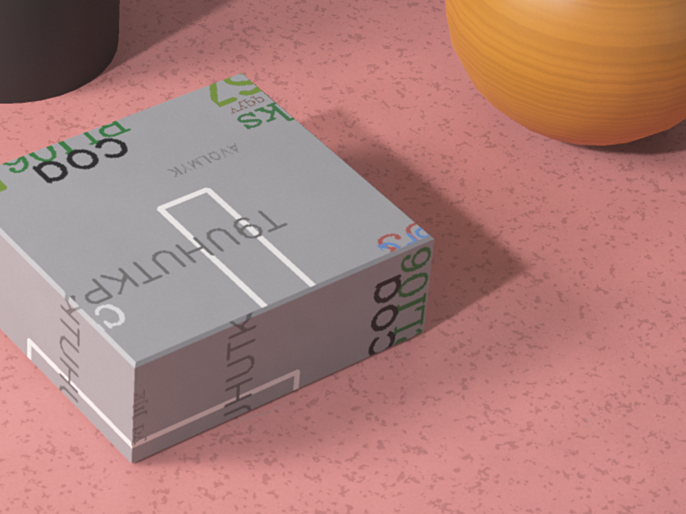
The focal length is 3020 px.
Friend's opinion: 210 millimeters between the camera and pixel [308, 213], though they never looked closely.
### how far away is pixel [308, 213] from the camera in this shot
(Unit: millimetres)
701

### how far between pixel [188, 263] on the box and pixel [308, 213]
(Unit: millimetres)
34

